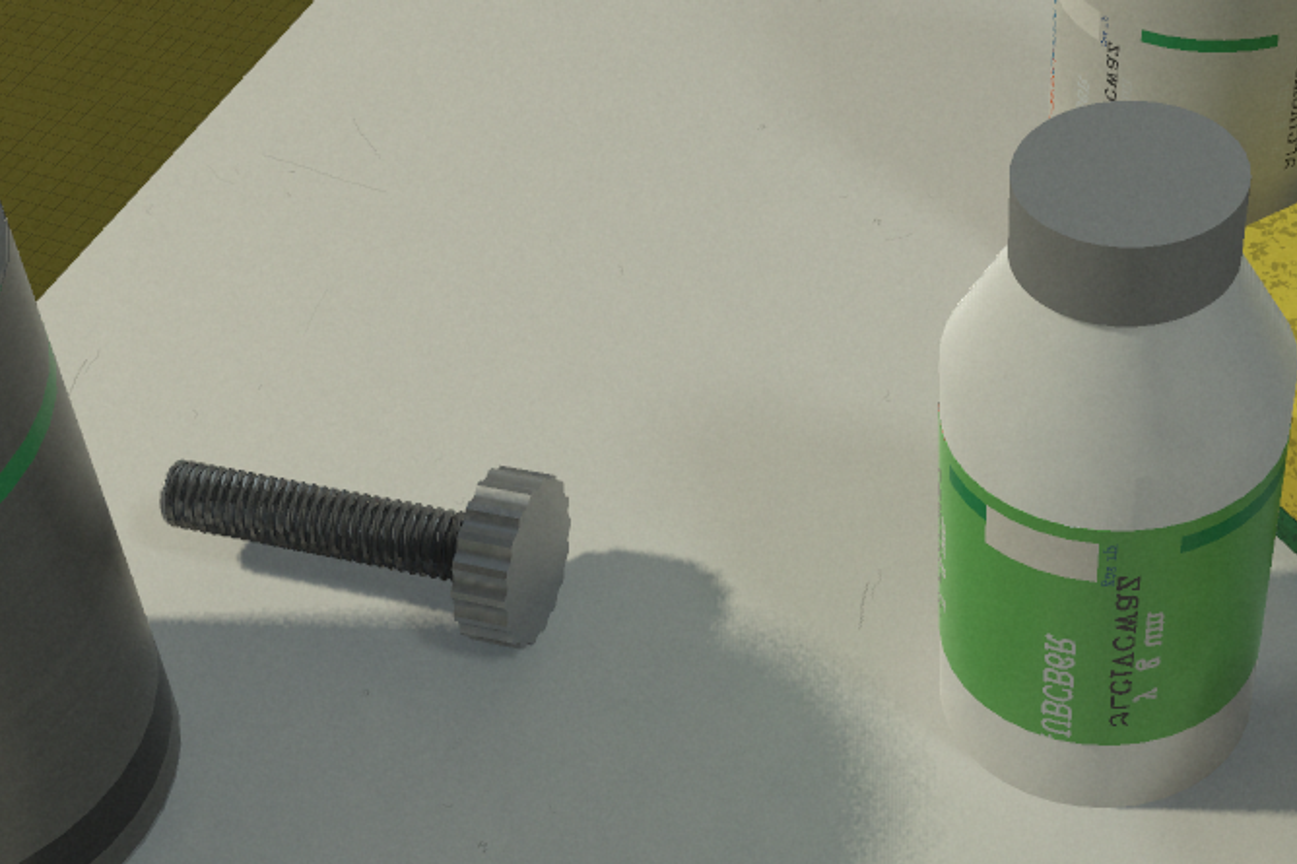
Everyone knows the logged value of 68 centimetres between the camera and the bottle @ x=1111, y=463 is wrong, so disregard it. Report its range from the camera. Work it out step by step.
True size ≈ 4.6 cm
Endpoints: (939, 449), (1287, 459)
Apparent size = √((1287 − 939)² + (459 − 449)²) = 348 px
Focal length ≈ 2470 px
Depth = focal length × true size / apparent size = 2470 × 4.6 / 348 = 32.6 cm
